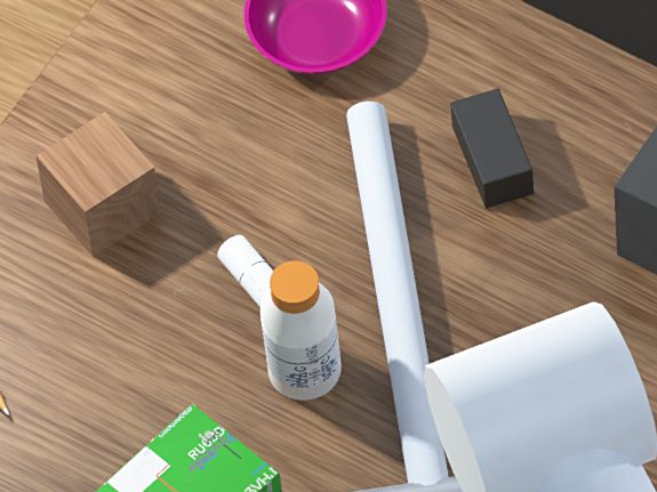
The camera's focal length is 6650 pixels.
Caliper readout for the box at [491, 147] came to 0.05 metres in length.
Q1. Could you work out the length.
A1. 0.05 metres

